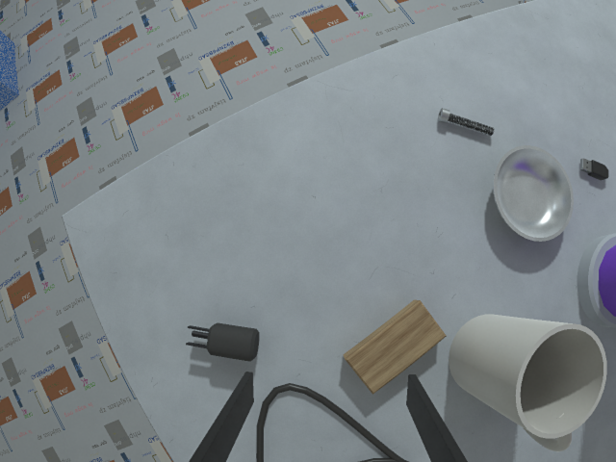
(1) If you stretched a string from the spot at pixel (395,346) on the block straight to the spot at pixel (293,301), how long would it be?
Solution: 0.084 m.
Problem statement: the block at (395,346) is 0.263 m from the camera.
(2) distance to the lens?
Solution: 0.263 m.
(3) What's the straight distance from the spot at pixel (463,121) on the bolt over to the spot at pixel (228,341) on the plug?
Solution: 0.259 m.
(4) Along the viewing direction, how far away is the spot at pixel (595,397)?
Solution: 0.169 m.
